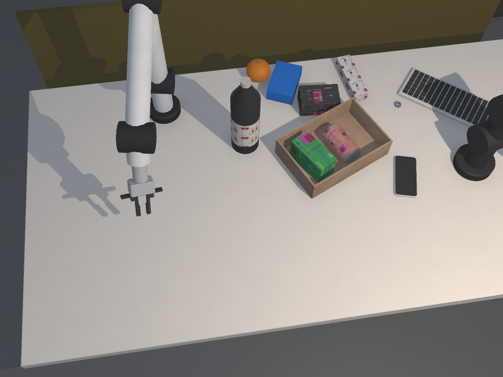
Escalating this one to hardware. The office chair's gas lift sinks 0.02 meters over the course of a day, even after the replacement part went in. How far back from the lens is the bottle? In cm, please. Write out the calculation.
True span: about 8.5 cm
Edges: (230, 115), (259, 115)
Span in the image = 259 - 230 = 29 px
Focal length: about 600 px
Distance from the camera = focal length * true span / span in the image = 600 * 8.5 / 29 = 175.9 cm
